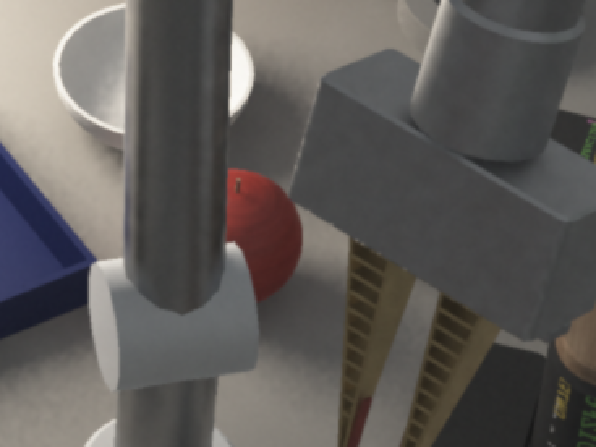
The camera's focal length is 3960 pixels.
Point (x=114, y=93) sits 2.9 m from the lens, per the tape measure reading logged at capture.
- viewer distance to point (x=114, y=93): 2.9 m.
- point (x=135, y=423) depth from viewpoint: 2.53 m.
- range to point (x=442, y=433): 2.68 m.
